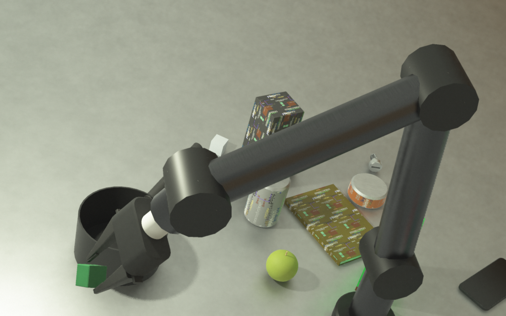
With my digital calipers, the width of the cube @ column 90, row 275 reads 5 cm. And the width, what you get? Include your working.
Physical size ≈ 5.0 cm (as stated)
Answer: 5.0 cm
